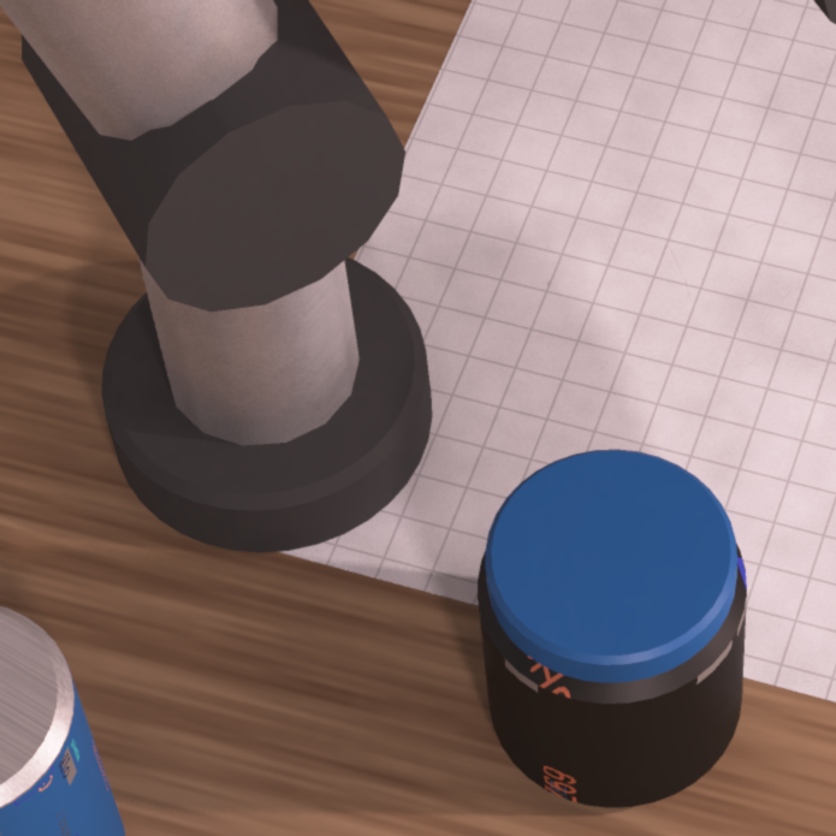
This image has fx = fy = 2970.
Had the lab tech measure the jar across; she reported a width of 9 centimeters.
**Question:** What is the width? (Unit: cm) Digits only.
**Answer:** 9

